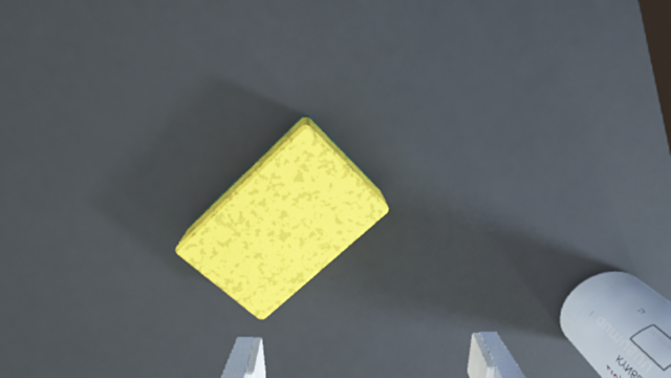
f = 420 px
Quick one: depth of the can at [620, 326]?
263 millimetres
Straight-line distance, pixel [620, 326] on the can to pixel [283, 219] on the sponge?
219 millimetres
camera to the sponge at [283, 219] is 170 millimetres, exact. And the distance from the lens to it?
170 millimetres
